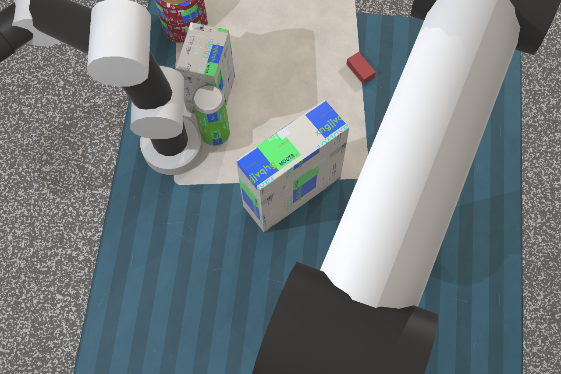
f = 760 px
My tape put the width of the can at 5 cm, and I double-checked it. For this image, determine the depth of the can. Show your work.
True span = 5.0 cm, as given
Endpoints: (196, 118), (226, 111)
Span in pixels = √((226 - 196)² + (118 - 111)²) = 31 px
Distance = focal length × true span / span in pixels = 760 × 5.0 / 31 = 122.6 cm
